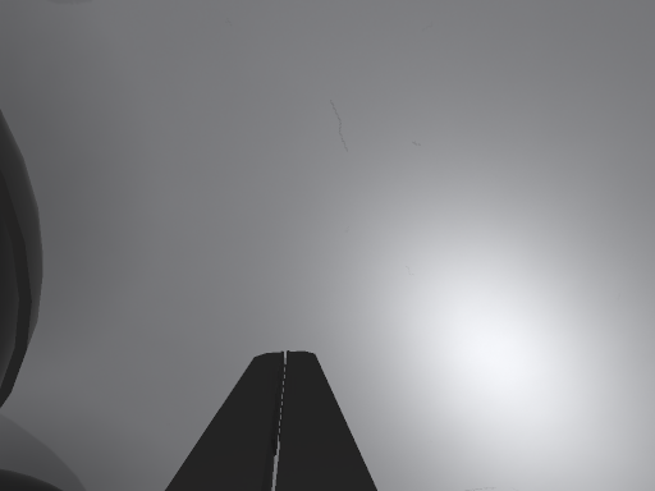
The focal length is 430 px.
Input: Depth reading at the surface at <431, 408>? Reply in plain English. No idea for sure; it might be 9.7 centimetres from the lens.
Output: Around 20.8 centimetres.
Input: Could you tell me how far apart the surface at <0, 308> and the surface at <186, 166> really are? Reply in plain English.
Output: My estimate is 8 centimetres.
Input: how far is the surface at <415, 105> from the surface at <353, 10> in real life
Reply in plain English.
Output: Around 3.6 centimetres, point to point.
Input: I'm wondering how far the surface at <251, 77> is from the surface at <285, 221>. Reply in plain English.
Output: It comes to 5.2 centimetres.
